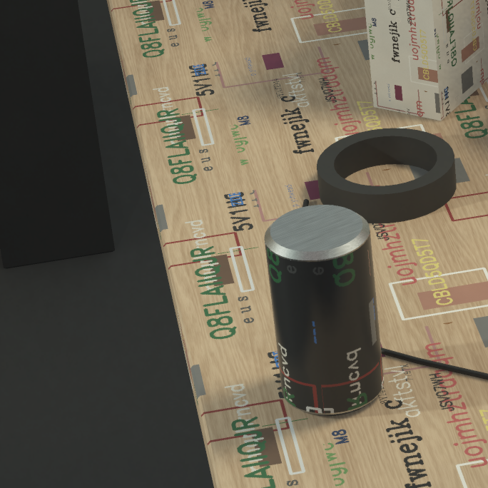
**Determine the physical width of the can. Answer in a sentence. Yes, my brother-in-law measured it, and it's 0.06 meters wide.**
The physical width of the can comes out to 0.06 meters.

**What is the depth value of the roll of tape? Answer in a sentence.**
Relative to the camera, the roll of tape sits at a depth of 1.76 meters.

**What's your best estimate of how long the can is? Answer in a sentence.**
The span of the can along its longest direction is 0.12 meters.

